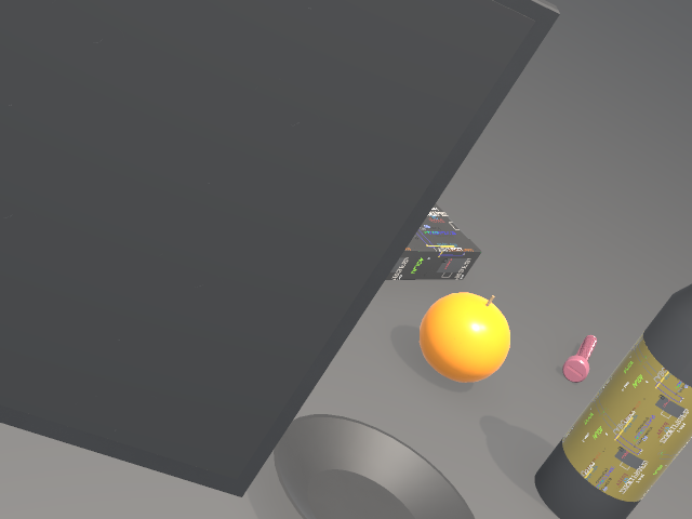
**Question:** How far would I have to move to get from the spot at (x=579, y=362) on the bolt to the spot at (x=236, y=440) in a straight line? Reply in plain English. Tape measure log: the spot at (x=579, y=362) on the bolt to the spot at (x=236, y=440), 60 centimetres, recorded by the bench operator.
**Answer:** 60 centimetres, as you mentioned.

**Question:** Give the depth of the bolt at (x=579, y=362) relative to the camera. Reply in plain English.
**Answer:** 138.9 centimetres from the camera.

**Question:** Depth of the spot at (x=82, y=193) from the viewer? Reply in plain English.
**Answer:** 75 centimetres.

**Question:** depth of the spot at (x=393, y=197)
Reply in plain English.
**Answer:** That's 77.9 centimetres.

